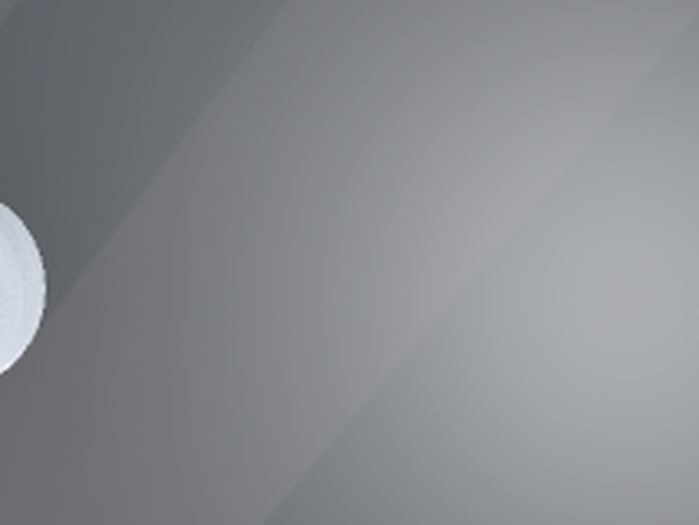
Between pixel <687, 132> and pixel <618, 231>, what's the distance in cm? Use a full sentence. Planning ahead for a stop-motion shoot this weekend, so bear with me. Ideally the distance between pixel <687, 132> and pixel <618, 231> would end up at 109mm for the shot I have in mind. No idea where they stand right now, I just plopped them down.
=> The 3D distance between pixel <687, 132> and pixel <618, 231> comes to 1.9 centimeters.
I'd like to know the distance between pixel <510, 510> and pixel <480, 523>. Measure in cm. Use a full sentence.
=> From pixel <510, 510> to pixel <480, 523> it is 0.5 centimeters.
